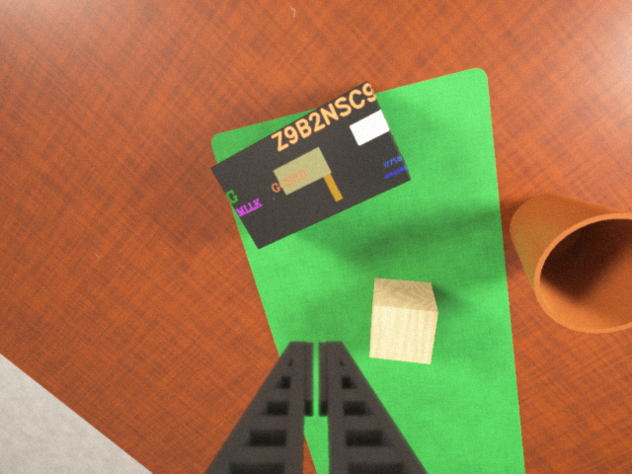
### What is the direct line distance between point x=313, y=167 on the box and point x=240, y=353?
225 mm

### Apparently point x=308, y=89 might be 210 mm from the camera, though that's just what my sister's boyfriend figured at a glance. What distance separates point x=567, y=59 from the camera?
262 mm

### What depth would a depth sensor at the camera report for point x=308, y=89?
294 mm

